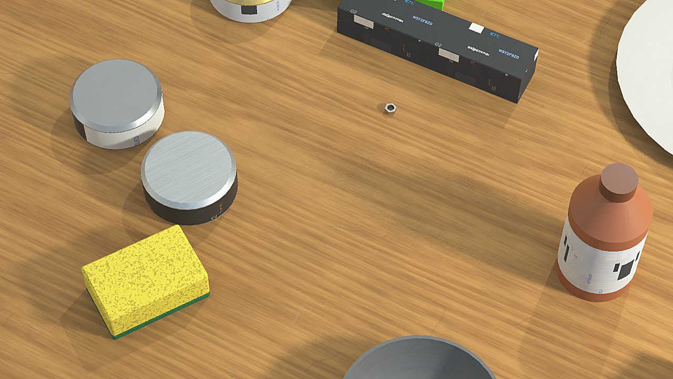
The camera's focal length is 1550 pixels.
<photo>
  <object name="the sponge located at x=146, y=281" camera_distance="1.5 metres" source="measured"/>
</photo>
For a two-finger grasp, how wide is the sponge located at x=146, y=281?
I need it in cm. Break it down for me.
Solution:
Distance from the camera ≈ 150.0 cm (as stated)
Edge pixels: (130, 245), (163, 317)
Apparent size = √((163 − 130)² + (317 − 245)²) = 79 px
True size = distance from the camera × apparent size ÷ focal length = 150.0 × 79 ÷ 1550 = 7.6 cm
